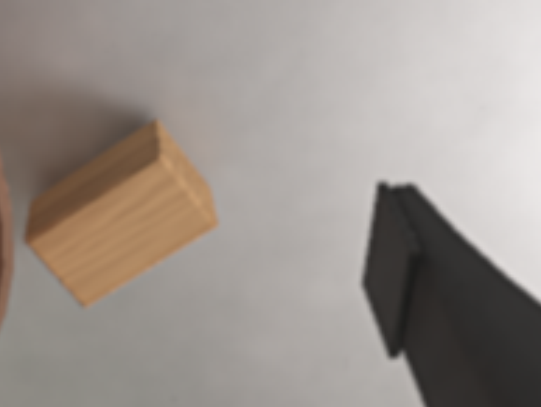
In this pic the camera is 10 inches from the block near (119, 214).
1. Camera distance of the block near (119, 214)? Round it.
10 inches.
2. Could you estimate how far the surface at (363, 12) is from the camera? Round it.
10 inches.
